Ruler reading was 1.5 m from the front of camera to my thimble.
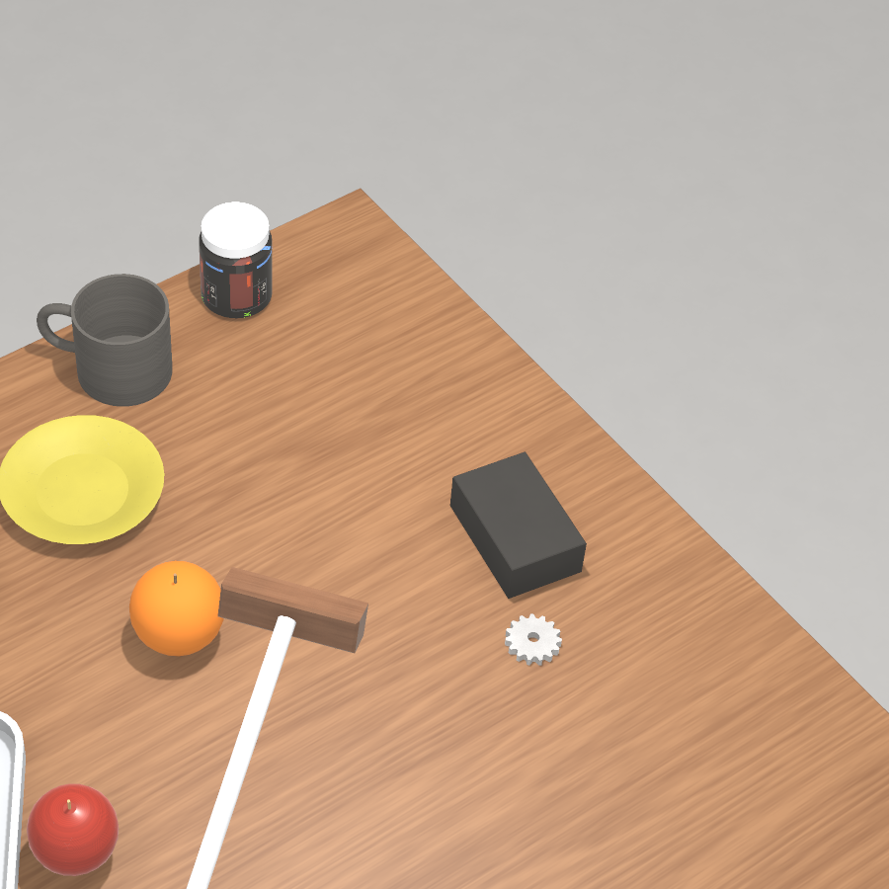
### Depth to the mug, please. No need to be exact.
2 m

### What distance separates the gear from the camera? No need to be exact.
1.8 m

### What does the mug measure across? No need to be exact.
0.1 m

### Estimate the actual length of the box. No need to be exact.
0.1 m

